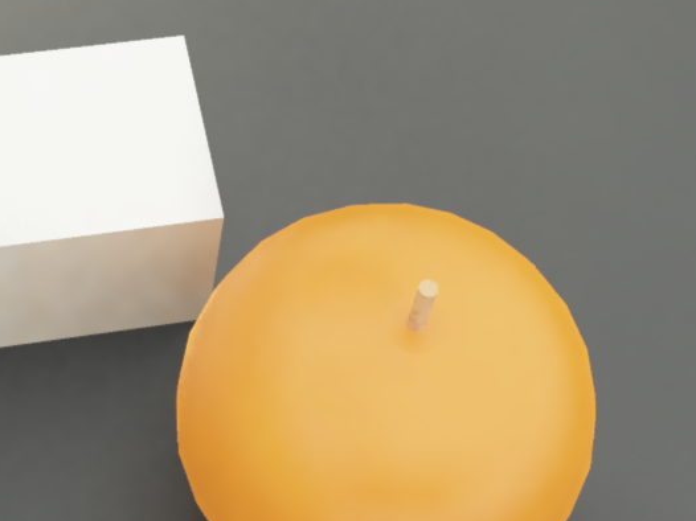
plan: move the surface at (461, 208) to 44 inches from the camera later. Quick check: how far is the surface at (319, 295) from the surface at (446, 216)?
1 inch.
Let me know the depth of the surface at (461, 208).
13.1 inches.
